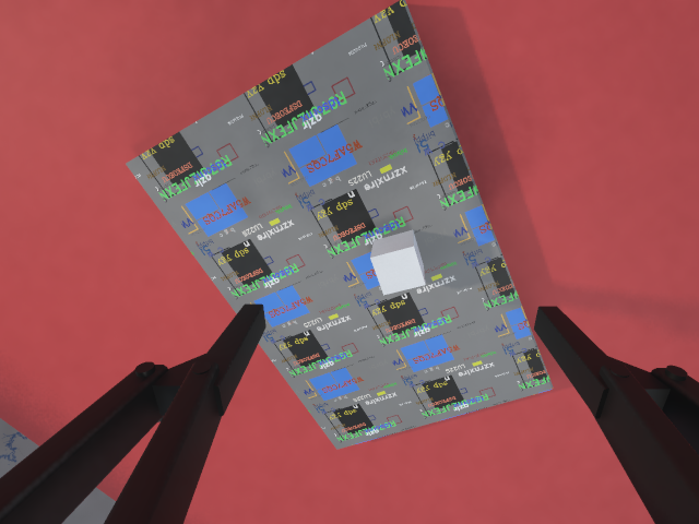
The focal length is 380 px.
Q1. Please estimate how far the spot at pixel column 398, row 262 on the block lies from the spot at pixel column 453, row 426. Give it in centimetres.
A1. 14.3 cm

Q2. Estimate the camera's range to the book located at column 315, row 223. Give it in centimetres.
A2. 18 cm

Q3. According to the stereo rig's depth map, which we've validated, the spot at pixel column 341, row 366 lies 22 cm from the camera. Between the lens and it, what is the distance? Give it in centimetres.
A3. 22 cm

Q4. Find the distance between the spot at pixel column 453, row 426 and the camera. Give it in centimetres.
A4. 24.7 cm

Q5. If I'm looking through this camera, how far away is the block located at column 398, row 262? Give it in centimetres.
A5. 16.4 cm

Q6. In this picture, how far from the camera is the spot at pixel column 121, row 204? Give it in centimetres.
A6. 20.8 cm

